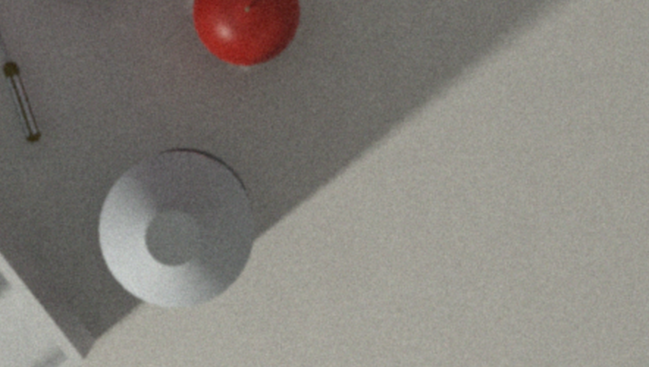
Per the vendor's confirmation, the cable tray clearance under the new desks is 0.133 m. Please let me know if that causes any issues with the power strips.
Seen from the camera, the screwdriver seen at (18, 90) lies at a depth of 1.431 m.
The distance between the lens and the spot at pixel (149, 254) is 1.167 m.
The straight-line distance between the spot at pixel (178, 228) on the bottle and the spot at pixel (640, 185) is 0.436 m.
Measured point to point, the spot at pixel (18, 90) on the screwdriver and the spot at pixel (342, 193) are 0.229 m apart.
